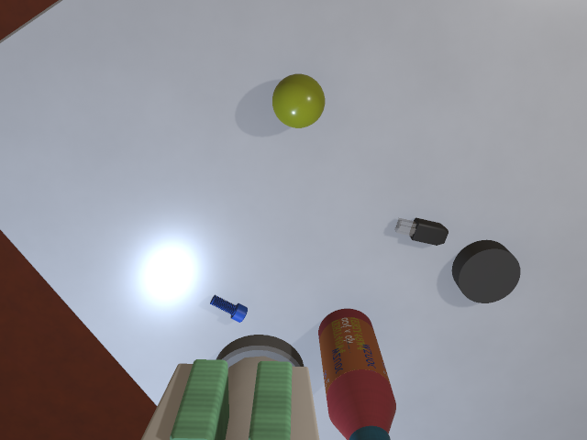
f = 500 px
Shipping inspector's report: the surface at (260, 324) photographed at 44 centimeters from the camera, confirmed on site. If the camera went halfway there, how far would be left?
22 centimeters
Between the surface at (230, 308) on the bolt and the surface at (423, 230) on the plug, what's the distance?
17.2 centimeters
